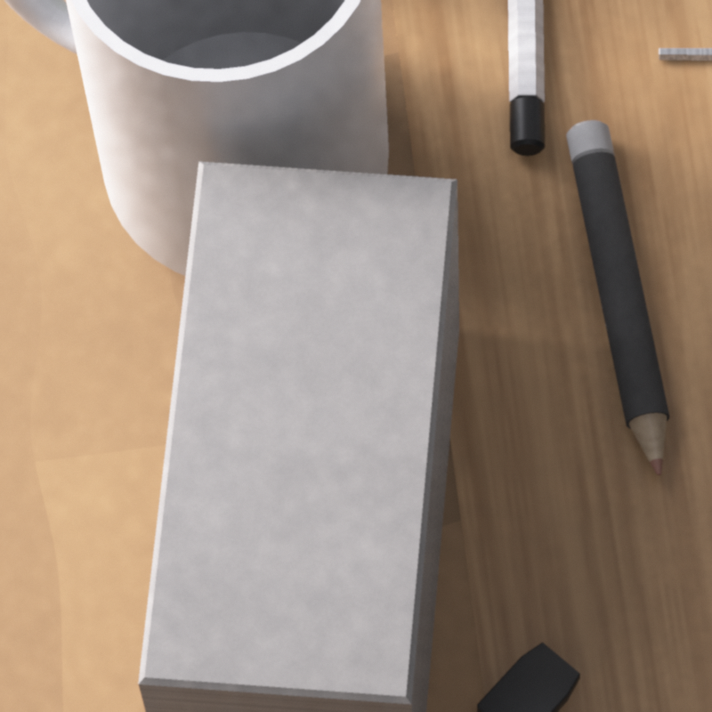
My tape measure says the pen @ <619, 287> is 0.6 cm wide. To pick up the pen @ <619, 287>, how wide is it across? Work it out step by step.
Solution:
True size = 0.6 cm (as stated)
Answer: 0.6 cm
